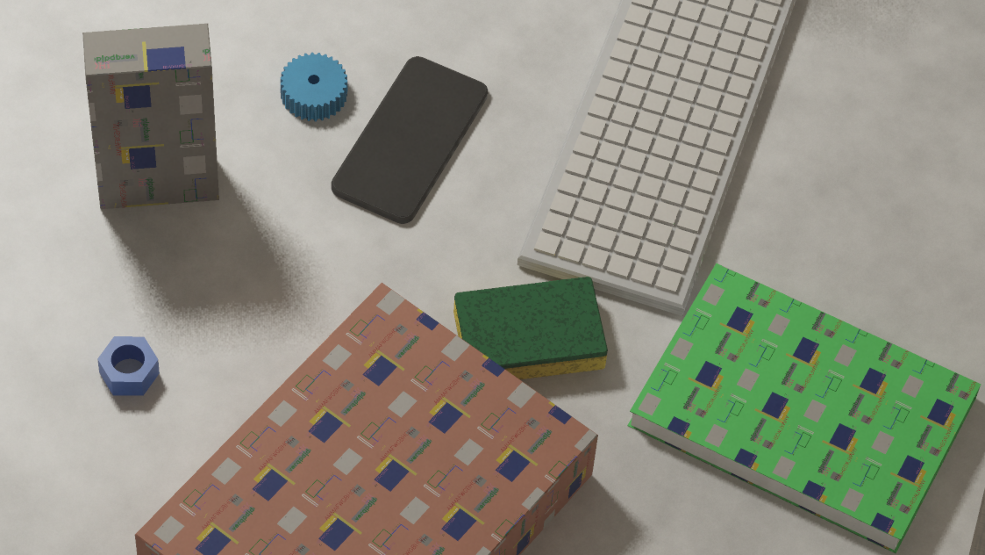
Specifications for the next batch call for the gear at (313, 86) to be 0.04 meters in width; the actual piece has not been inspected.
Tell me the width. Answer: about 0.05 meters
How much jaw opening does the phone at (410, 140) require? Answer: about 0.07 meters
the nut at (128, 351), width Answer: about 0.04 meters
